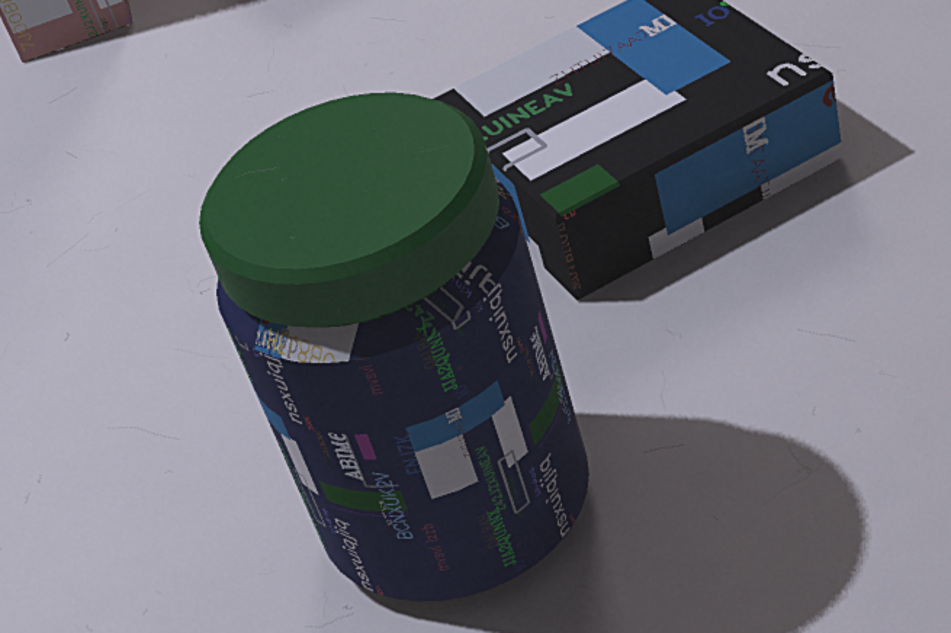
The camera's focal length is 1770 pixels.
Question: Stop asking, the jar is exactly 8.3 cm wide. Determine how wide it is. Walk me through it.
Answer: Actual span ≈ 8.3 cm (as stated)
So the width is 8.3 cm.
